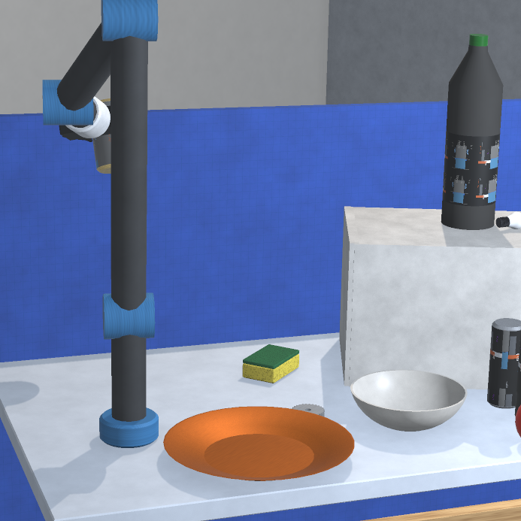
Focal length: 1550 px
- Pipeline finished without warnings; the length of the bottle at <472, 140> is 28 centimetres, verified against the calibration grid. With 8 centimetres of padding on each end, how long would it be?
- 44 centimetres
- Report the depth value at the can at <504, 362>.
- 212 centimetres
